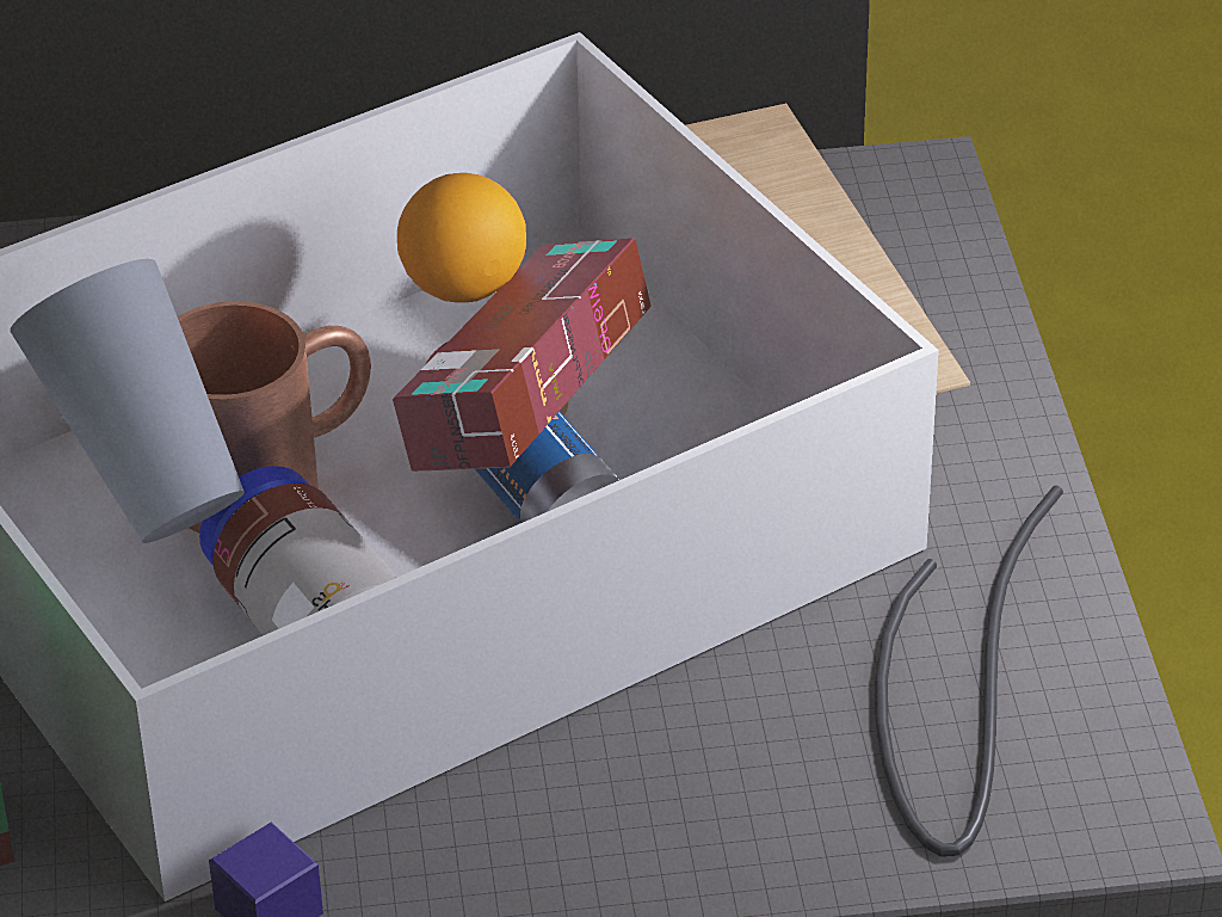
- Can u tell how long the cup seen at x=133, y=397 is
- 0.12 m
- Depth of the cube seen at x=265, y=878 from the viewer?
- 1.48 m
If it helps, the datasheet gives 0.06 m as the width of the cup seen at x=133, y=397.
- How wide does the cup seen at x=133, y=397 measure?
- 0.06 m
